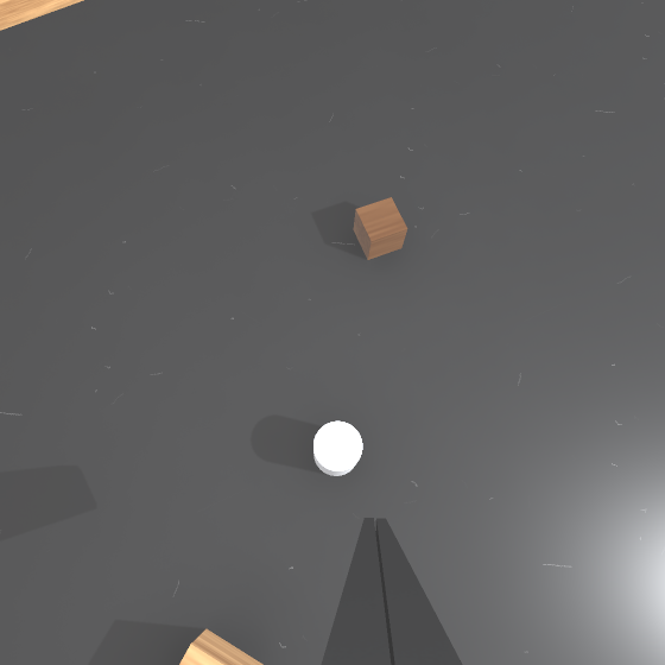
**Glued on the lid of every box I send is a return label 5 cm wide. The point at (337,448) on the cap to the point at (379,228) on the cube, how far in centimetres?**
11

